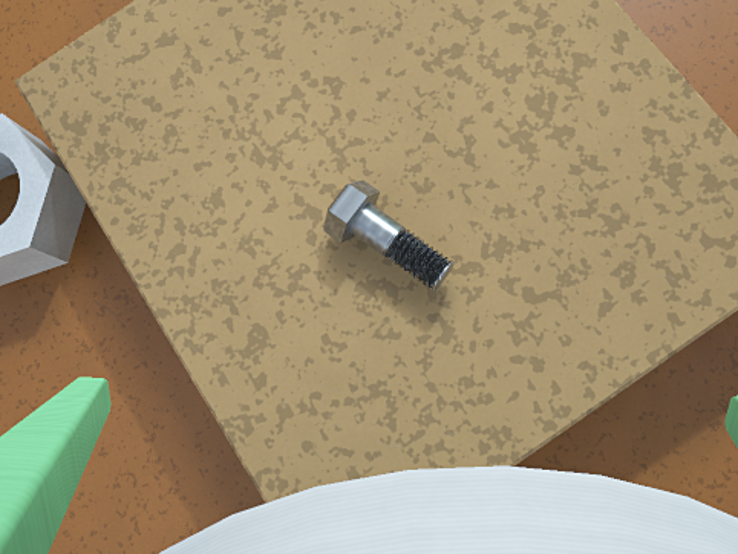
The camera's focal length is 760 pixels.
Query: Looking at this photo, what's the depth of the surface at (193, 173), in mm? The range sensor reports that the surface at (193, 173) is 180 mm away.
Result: 180
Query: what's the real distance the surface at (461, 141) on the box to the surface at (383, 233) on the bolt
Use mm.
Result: 31
